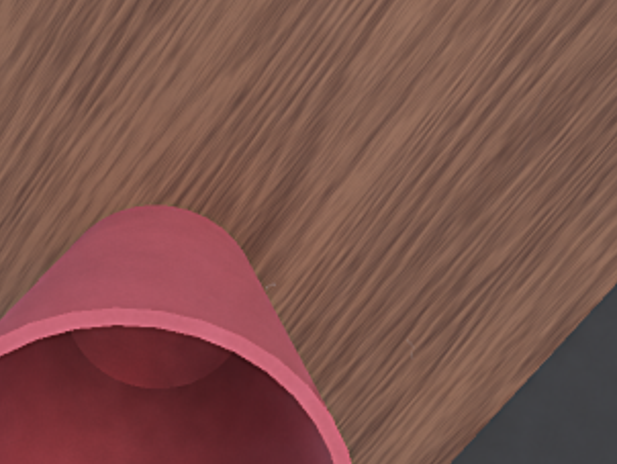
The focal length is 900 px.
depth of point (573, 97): 24.9 centimetres.
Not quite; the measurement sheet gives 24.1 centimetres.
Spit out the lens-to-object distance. 24.1 centimetres.
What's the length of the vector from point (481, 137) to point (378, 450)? 9.6 centimetres.
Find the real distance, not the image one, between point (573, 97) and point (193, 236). 10.7 centimetres.
